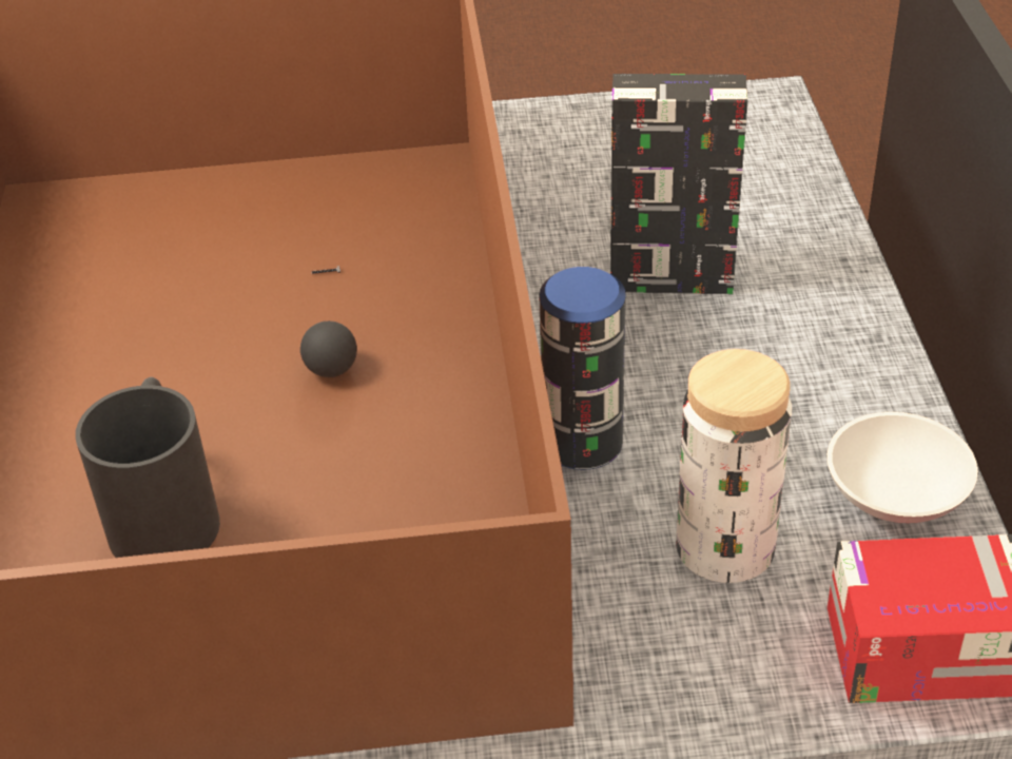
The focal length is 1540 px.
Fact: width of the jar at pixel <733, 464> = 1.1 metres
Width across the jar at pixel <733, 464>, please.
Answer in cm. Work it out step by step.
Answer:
1.1 metres can't be right, so I'll go by the picture.
Depth ≈ 88.1 cm
Edge pixels: (680, 462), (784, 469)
Apparent span = √((784 - 680)² + (469 - 462)²) = 104 px
Physical span = depth · apparent span / focal length = 88.1 · 104 / 1540 = 5.9 cm
